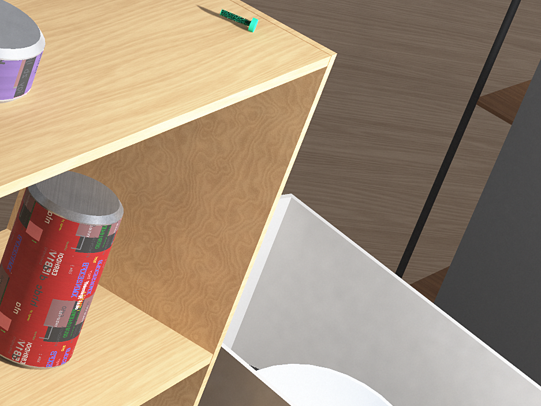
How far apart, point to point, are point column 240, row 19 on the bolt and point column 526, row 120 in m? ~0.48 m
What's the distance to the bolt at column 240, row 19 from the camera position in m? ~1.47 m
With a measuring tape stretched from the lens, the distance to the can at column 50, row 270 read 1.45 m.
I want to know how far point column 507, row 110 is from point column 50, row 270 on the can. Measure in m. ~1.6 m
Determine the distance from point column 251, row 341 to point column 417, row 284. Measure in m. ~1.17 m
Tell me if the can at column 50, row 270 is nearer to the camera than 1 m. no
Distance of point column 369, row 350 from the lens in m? ~1.91 m
